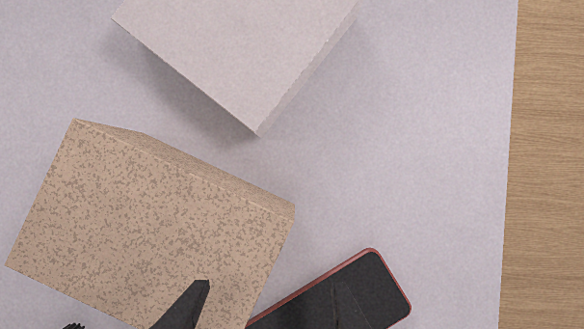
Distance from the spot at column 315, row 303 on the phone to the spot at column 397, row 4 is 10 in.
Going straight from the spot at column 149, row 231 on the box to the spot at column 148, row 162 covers 1.5 in.
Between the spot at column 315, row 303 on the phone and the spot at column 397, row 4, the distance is 10 in.
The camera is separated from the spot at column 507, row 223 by 39.3 in.
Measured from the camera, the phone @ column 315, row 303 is 9.4 in away.
